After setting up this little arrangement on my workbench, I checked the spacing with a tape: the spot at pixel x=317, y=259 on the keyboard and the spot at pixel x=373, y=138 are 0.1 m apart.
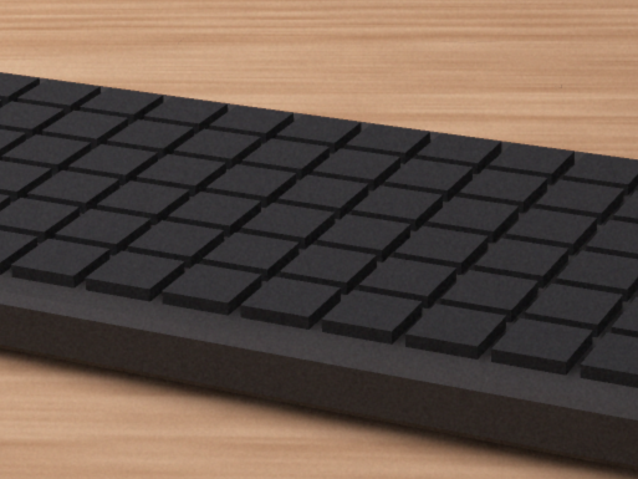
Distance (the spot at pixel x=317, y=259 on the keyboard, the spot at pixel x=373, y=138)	0.1 m
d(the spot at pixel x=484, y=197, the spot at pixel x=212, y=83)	0.208 m
